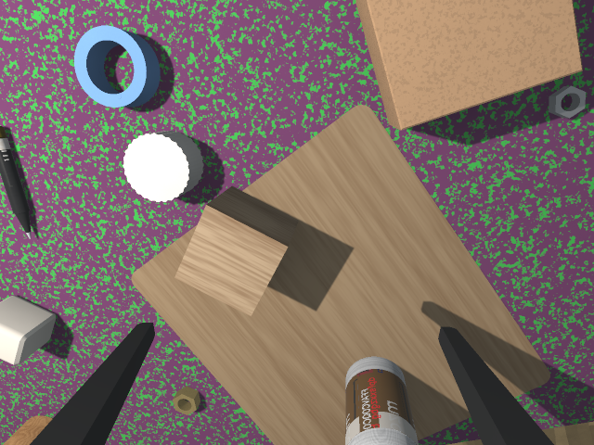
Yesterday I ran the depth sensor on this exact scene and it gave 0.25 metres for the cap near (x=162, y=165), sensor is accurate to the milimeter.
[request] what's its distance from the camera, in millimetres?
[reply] 250
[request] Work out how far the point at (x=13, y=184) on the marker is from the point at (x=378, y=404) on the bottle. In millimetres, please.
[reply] 305
